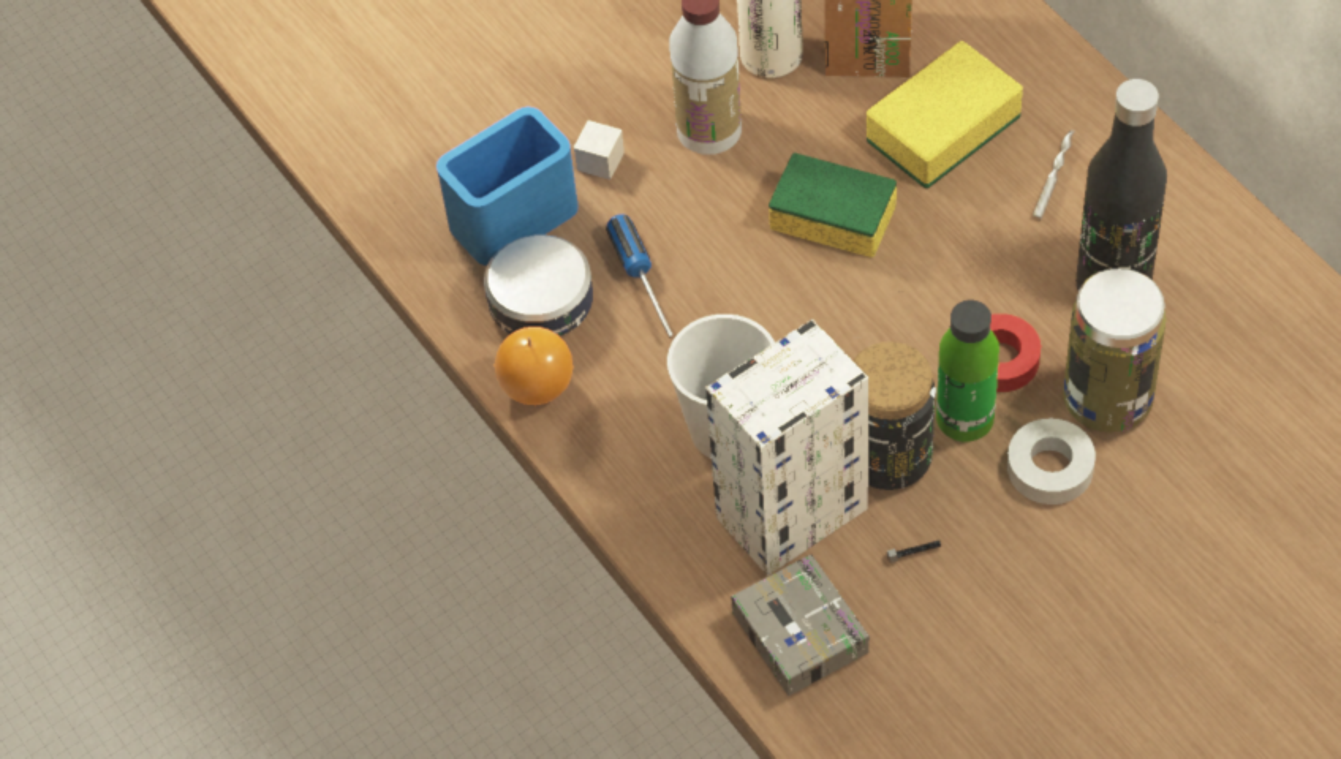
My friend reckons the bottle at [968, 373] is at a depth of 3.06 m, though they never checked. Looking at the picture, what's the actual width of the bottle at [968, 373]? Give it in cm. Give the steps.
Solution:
Distance ≈ 208.6 cm
Edges: (938, 369), (996, 372)
Size in pixels = sqrt((996 - 938)^2 + (372 - 369)^2) = 58 px
Focal length ≈ 2810 px
Real size = distance * size in pixels / focal length = 208.6 * 58 / 2810 = 4.3 cm
